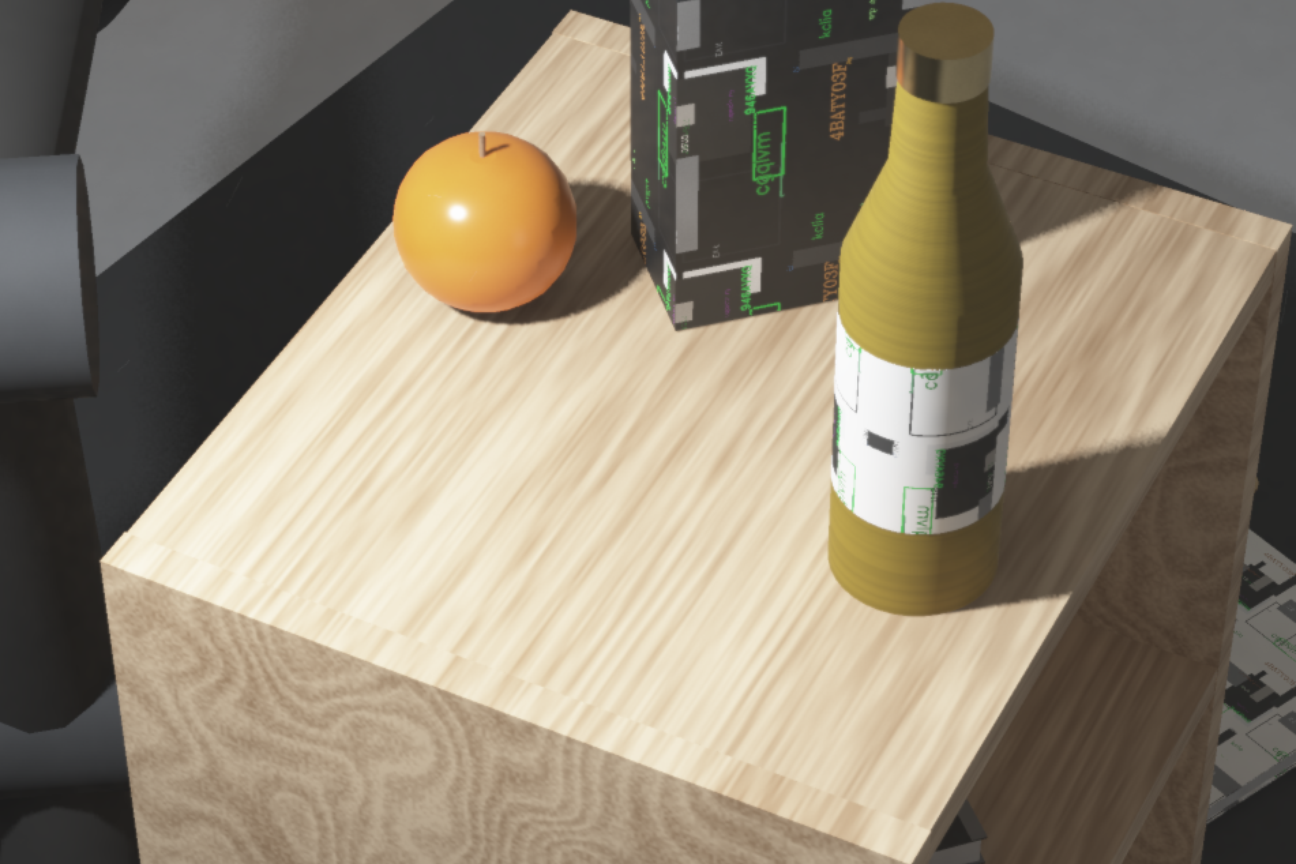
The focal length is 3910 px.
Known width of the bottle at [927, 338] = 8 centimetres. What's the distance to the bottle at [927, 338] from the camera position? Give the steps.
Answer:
Real size ≈ 8.0 cm, as given
Opposite edges: (838, 304), (1019, 313)
Size in the image = √((1019 − 838)² + (313 − 304)²) = 181 px
Depth = focal length × real size / size in the image = 3910 × 8.0 / 181 = 172.8 cm
